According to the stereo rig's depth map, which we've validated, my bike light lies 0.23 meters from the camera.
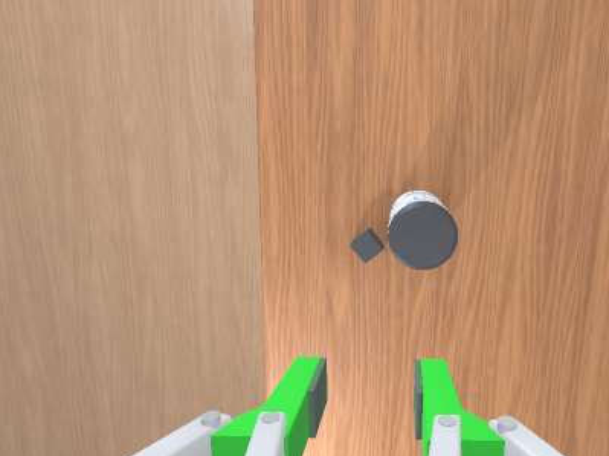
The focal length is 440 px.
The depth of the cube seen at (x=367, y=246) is 0.5 meters.
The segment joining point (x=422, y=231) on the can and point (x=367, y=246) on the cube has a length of 0.12 meters.
